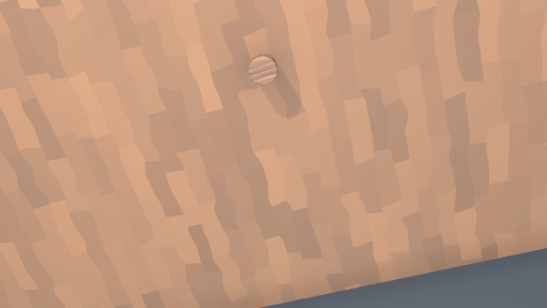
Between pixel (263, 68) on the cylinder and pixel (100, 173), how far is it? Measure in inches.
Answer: Roughly 8 in.
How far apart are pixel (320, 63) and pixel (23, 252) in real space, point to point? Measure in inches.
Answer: Somewhere around 15 in.
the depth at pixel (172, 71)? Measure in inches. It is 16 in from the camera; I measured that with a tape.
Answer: The depth is 16 in.
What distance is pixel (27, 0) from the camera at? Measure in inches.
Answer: The depth is 15 in.
